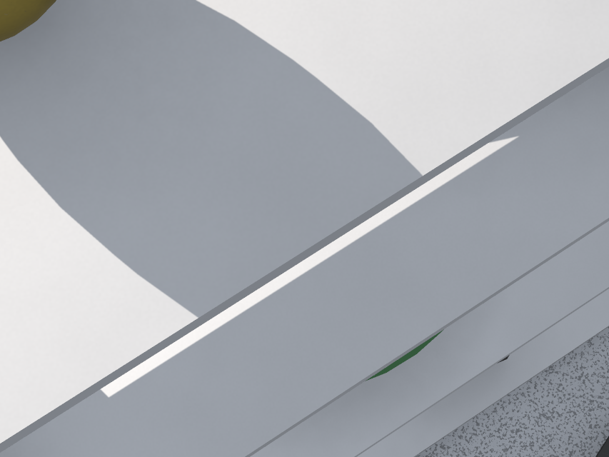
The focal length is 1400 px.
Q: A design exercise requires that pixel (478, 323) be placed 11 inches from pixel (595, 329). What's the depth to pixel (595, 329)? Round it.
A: 32 inches.
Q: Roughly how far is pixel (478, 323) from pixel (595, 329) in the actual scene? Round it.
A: 8 inches.
